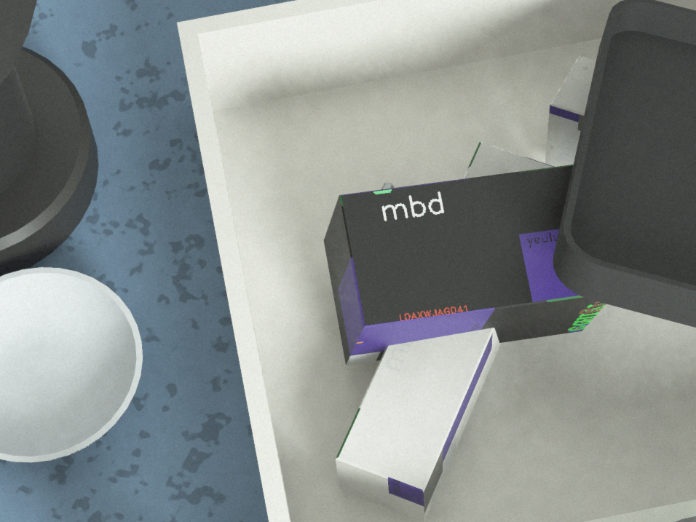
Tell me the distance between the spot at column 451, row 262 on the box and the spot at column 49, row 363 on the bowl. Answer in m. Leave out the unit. 0.213
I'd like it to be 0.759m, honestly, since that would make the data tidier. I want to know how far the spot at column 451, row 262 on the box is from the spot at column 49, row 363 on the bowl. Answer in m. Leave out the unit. 0.213
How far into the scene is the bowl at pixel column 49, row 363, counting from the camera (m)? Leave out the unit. 0.985
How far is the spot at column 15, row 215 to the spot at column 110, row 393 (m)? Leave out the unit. 0.1
